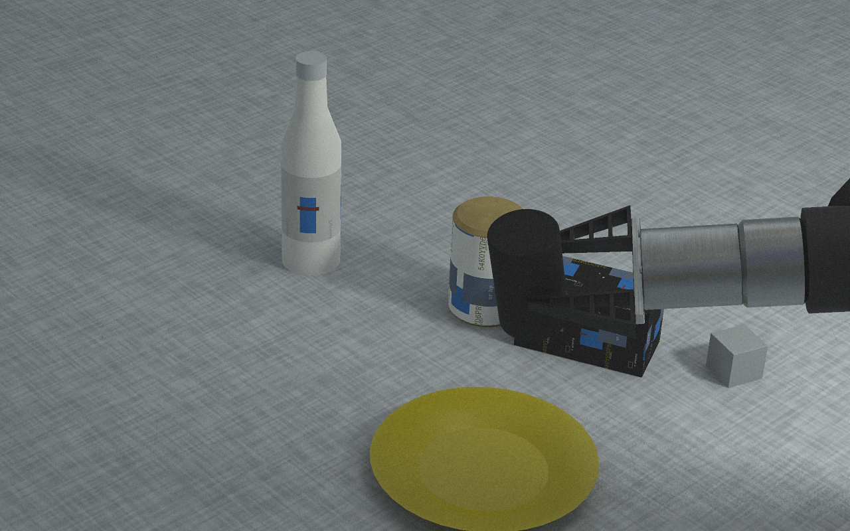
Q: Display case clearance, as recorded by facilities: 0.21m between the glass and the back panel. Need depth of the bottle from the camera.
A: Around 1.712m.
